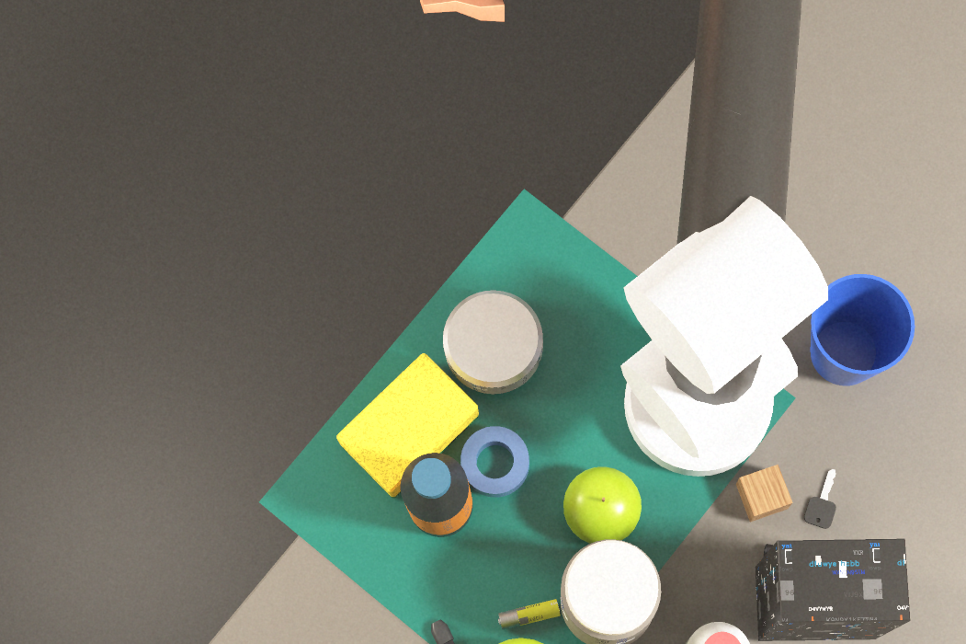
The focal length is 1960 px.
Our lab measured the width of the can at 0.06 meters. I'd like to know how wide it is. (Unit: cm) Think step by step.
Real size = 6.0 cm, as given
There's nothing to calculate: the width is 6.0 cm.
